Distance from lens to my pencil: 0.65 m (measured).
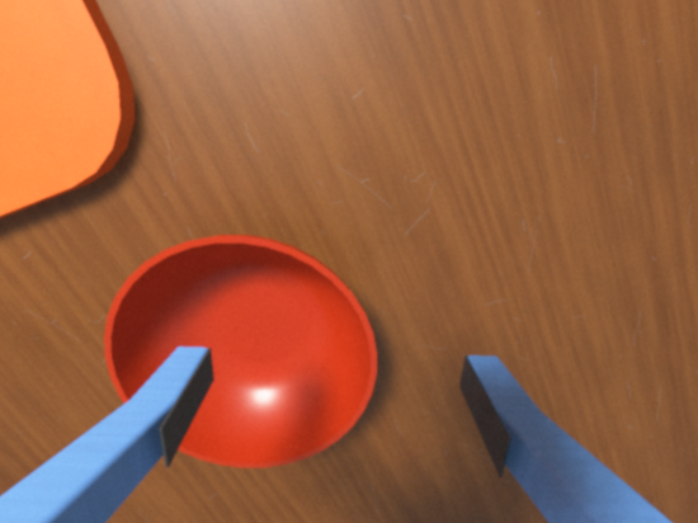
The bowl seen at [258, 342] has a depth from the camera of 0.213 m.
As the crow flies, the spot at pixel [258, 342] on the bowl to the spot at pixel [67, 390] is 0.128 m.
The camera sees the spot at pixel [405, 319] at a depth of 0.215 m.
